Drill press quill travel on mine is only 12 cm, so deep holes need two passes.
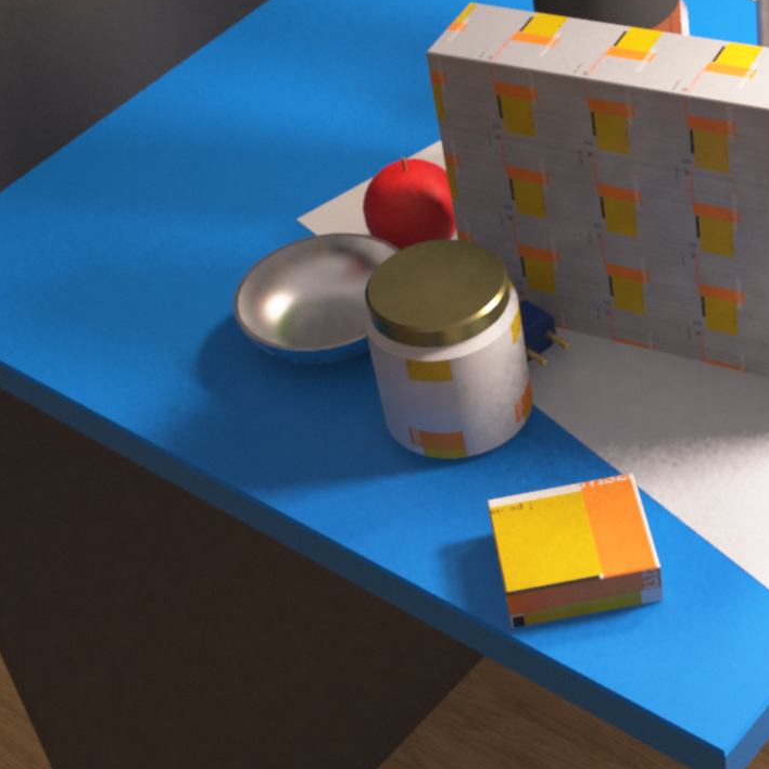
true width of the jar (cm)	8.5
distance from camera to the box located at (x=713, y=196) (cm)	105.4
